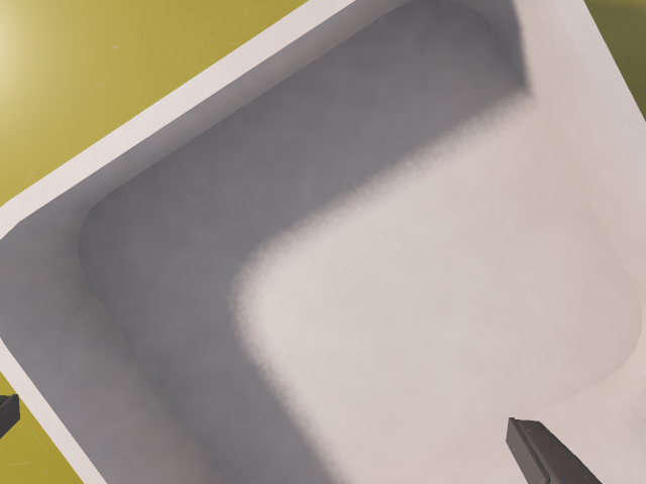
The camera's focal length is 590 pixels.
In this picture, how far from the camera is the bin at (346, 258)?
27.5cm
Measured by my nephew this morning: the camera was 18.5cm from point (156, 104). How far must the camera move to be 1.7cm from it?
16.8cm
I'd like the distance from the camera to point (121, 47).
25.2cm
